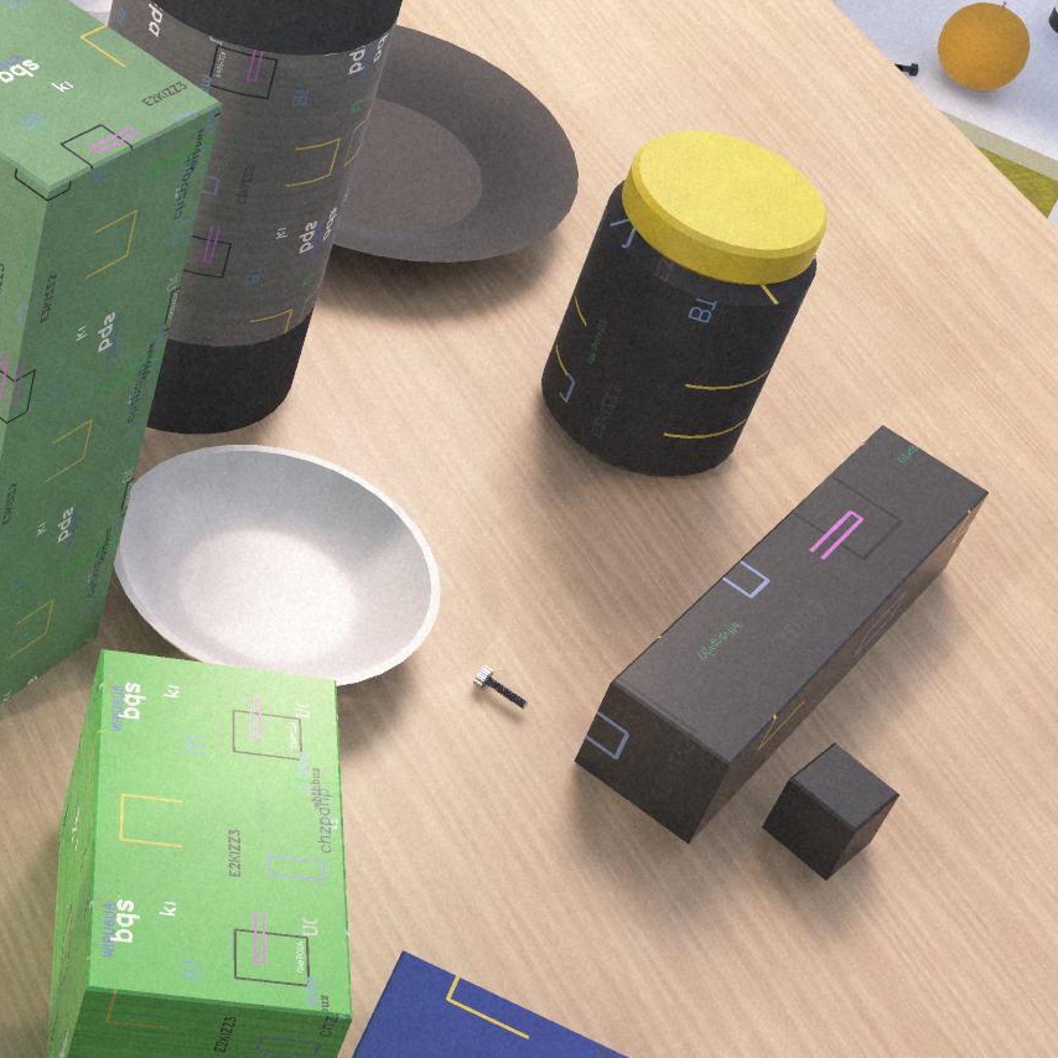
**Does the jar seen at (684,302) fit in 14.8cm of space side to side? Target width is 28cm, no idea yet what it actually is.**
Yes

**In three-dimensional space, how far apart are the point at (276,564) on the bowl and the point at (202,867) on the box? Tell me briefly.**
Somewhere around 19.8cm.

